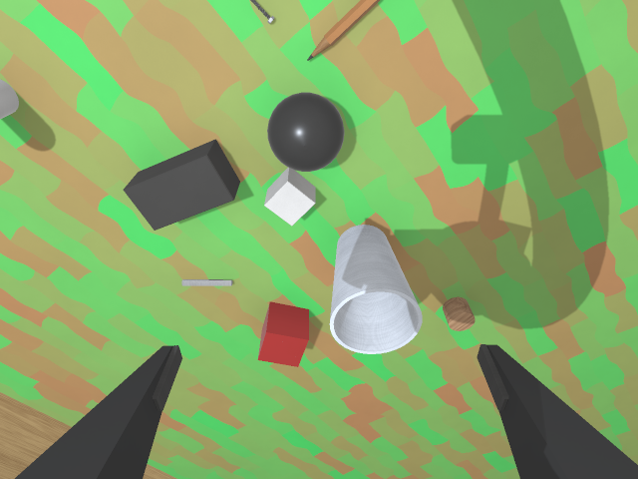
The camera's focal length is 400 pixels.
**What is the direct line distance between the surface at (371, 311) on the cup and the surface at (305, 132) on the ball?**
approx. 17 centimetres

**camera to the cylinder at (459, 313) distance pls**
approx. 41.2 centimetres

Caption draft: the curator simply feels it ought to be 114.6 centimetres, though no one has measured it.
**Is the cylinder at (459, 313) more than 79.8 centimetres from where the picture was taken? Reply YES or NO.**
NO

